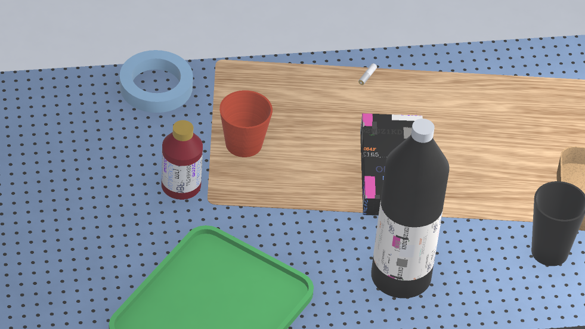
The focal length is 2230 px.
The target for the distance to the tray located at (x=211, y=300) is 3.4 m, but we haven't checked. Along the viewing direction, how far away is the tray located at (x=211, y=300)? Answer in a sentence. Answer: The depth is 3.18 m.
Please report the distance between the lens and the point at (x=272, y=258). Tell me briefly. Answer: Somewhere near 3.22 m.
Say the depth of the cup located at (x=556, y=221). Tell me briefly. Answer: About 3.18 m from the camera.
